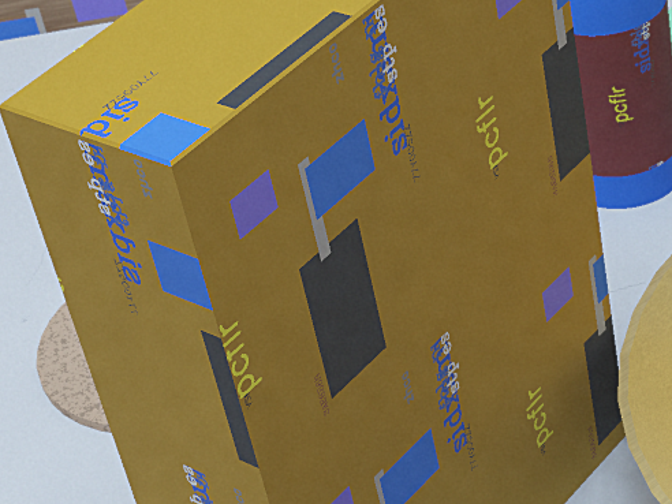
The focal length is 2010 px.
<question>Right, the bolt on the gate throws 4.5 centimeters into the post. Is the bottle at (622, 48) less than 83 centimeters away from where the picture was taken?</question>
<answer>yes</answer>
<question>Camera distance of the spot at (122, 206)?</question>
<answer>47.6 centimeters</answer>
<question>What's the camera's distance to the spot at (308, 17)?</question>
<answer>49.1 centimeters</answer>
